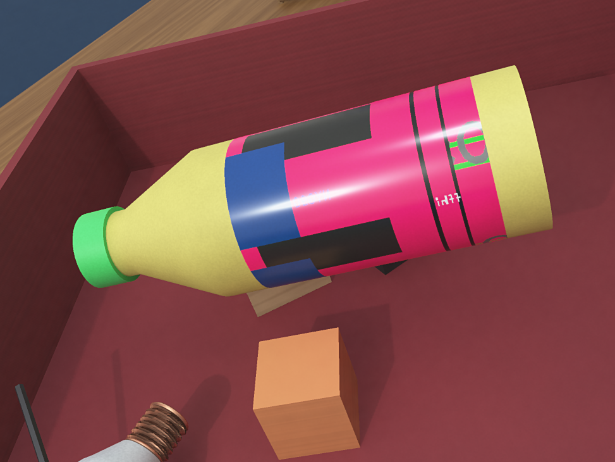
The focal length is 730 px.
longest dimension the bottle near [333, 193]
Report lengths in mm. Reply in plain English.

The overall length of the bottle near [333, 193] works out to 170 millimetres.

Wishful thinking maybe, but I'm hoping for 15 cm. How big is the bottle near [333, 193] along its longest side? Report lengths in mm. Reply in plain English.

The span of the bottle near [333, 193] along its longest direction is 170 millimetres.

